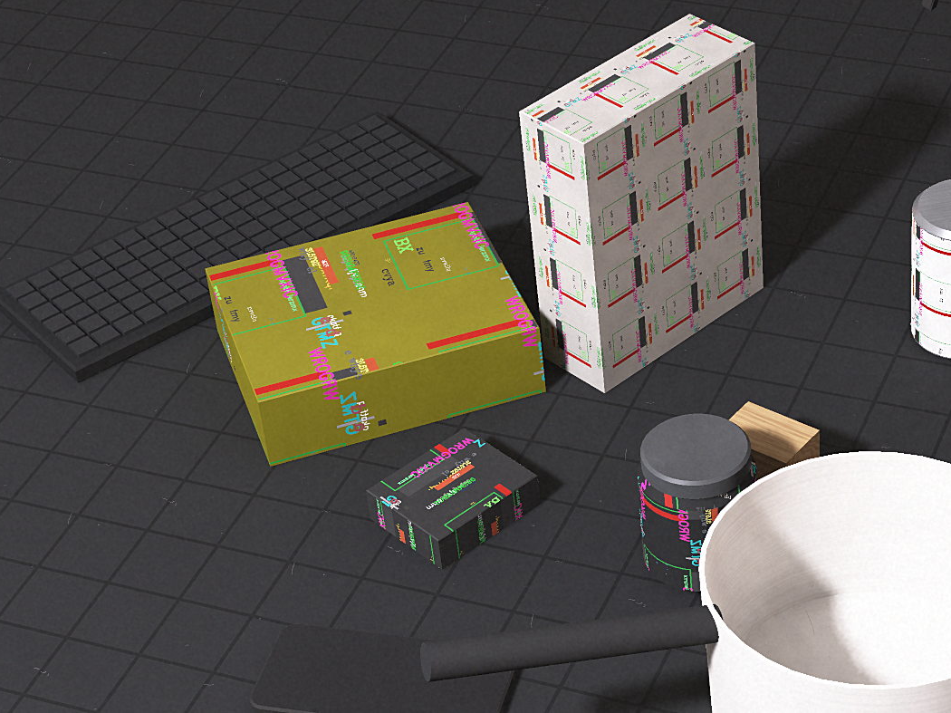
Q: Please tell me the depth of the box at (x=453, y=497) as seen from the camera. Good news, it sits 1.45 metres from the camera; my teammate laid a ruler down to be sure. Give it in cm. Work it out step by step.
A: Depth ≈ 145.0 cm, as given
Answer: 145.0 cm
